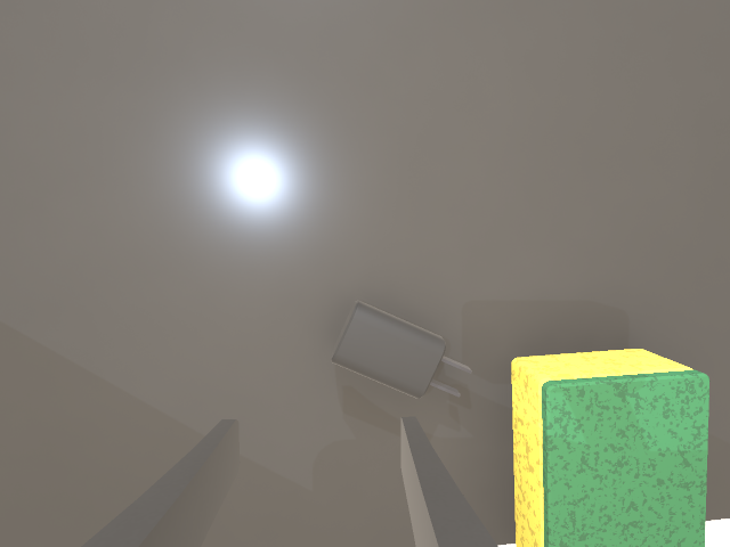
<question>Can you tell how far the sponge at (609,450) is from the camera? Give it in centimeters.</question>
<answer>16.2</answer>
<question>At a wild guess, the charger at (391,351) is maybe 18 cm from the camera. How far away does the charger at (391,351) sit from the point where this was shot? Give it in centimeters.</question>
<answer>17.4</answer>
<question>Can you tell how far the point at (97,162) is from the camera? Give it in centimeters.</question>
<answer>18</answer>
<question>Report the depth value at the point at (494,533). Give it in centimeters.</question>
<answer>20.6</answer>
